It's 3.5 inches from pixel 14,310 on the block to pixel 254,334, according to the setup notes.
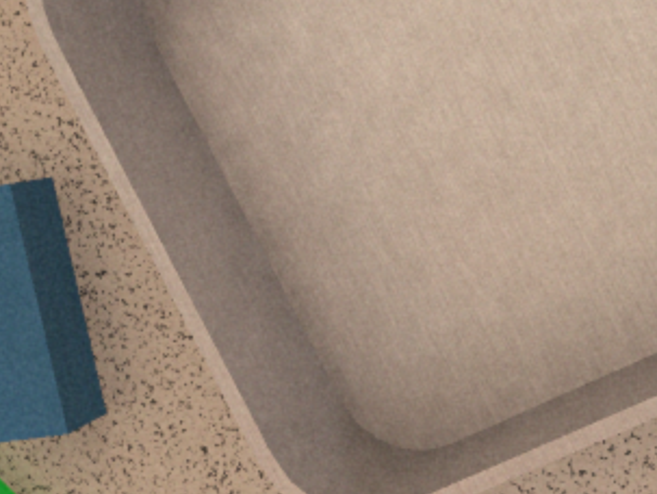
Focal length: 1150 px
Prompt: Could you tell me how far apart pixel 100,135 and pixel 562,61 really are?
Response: 5.1 inches.

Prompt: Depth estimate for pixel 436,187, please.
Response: 13.5 inches.

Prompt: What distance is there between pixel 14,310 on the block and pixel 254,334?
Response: 3.5 inches.

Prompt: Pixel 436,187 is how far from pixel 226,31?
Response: 3.2 inches.

